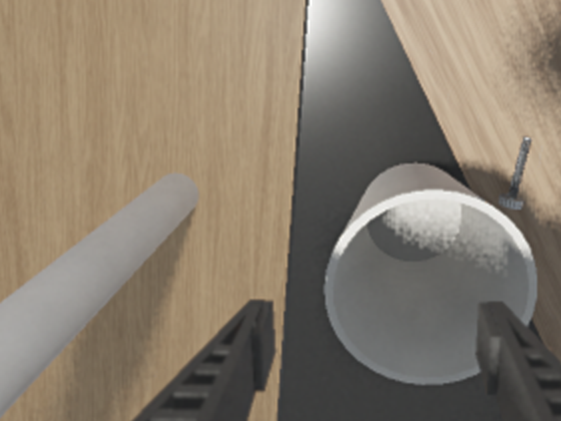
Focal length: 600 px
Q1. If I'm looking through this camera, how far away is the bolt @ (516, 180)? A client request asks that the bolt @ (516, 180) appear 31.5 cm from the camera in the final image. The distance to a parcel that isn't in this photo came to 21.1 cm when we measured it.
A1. Approximately 27.4 cm.

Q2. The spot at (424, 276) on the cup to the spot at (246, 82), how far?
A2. 97.3 cm or so.

